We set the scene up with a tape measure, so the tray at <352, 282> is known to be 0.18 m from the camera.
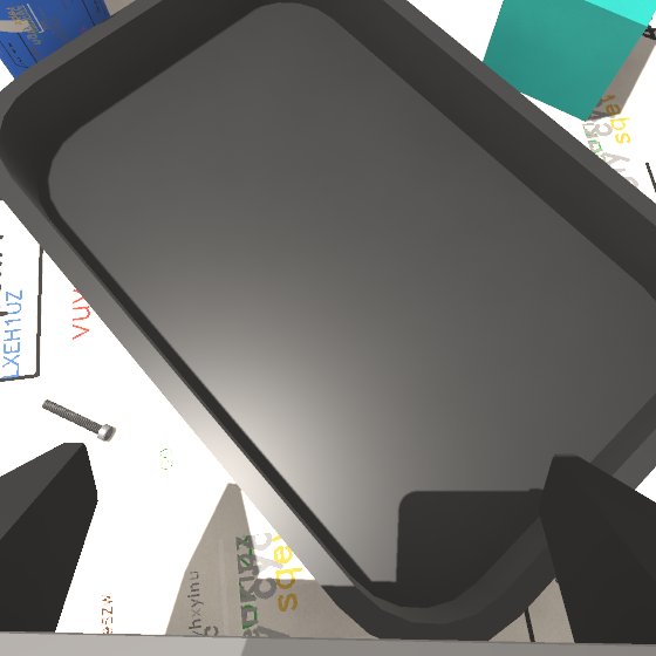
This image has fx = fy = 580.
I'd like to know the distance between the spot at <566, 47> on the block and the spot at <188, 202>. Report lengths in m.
approximately 0.13 m
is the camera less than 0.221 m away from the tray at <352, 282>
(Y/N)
Y
